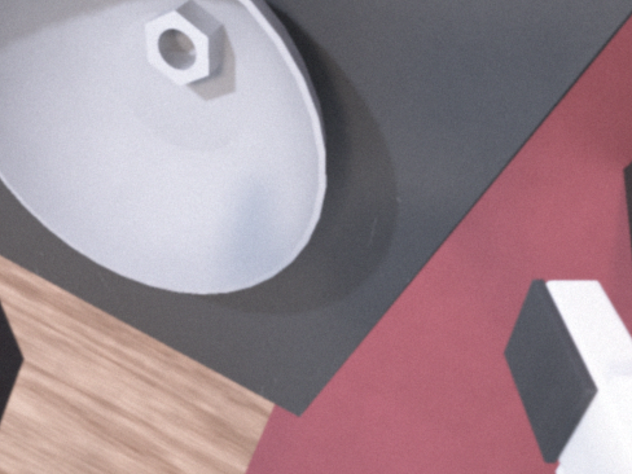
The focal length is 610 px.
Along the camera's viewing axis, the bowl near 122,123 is 346 millimeters out.
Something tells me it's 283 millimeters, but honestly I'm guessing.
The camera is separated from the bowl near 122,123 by 346 millimeters.
